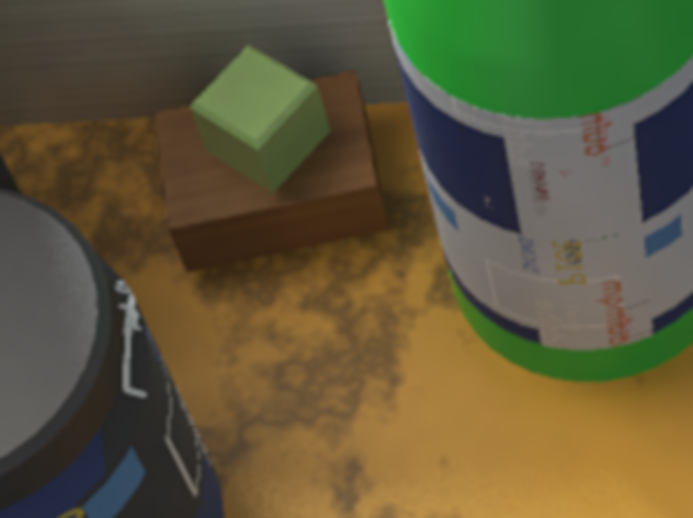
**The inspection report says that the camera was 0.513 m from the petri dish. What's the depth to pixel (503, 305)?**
Roughly 0.469 m

